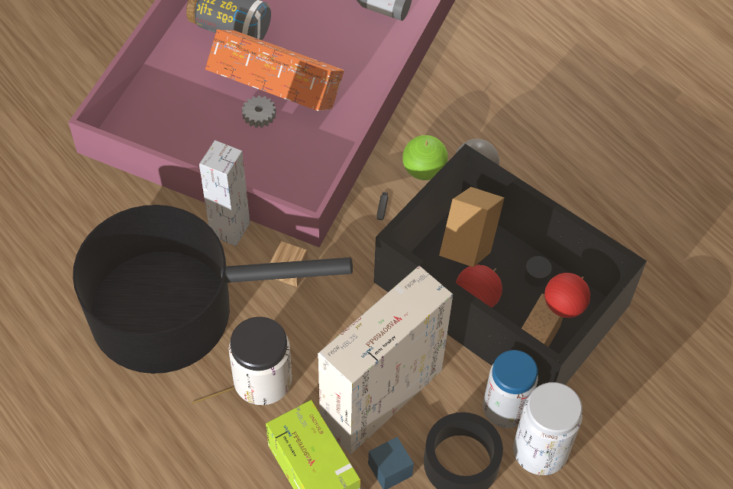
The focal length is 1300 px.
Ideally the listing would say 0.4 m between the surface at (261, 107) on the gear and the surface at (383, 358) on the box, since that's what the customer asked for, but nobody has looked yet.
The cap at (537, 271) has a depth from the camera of 1.8 m.
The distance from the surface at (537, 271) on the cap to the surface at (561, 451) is 0.3 m.
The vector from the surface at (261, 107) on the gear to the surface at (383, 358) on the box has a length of 0.6 m.
